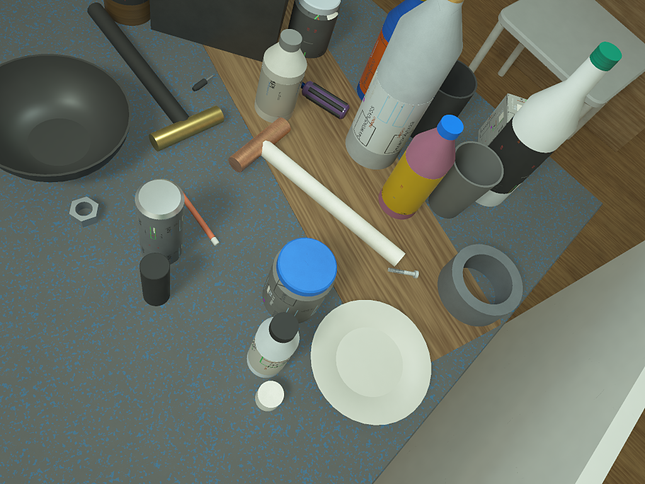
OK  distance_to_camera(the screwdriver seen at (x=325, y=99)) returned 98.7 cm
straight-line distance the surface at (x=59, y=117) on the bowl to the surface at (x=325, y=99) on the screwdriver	44.4 cm
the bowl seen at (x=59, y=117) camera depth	86.9 cm
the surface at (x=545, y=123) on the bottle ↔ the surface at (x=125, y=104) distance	63.7 cm
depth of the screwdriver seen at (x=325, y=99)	98.7 cm
